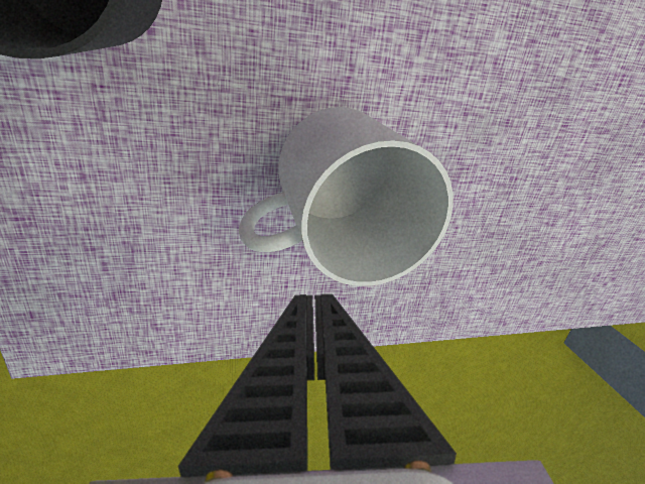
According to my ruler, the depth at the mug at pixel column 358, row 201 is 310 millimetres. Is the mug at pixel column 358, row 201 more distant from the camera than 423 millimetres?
No

